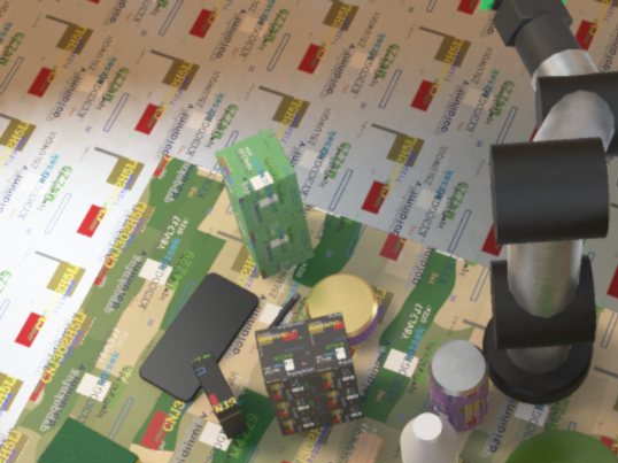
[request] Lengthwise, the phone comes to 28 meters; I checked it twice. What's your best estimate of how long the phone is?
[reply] 28 meters can't be right. It looks like about 0.16 meters.
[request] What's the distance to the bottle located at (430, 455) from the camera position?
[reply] about 1.56 meters
